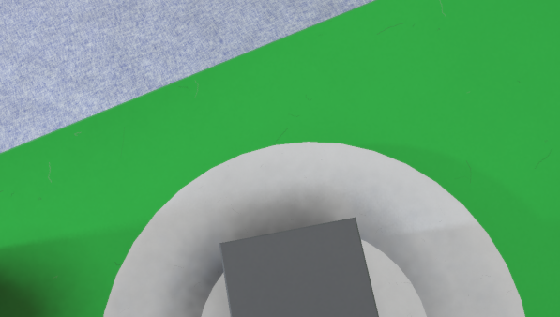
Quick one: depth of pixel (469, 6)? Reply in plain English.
Approximately 36.8 centimeters.

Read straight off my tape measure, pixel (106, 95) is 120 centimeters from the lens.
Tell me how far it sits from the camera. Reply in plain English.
The camera is 120 centimeters from pixel (106, 95).

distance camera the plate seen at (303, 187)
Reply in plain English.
Depth: 30.5 centimeters.

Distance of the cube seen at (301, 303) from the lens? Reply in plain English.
23.4 centimeters from the camera.

